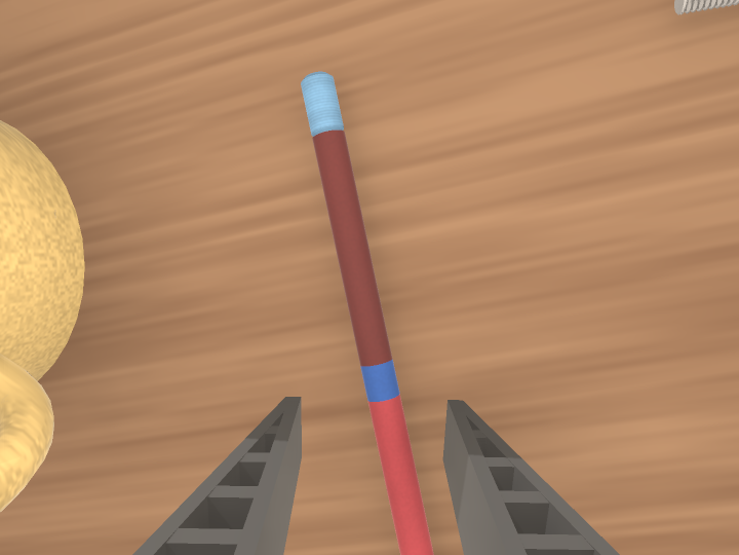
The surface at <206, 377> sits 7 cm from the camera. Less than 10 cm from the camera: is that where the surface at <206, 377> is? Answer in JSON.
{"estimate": true}

